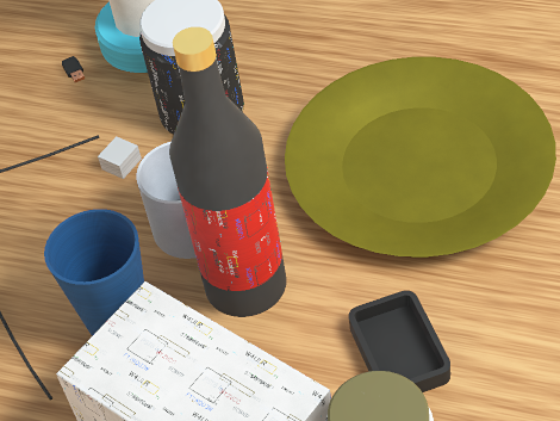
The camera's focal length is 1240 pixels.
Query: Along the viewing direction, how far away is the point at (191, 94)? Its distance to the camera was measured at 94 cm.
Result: Using the given value, 94 cm.
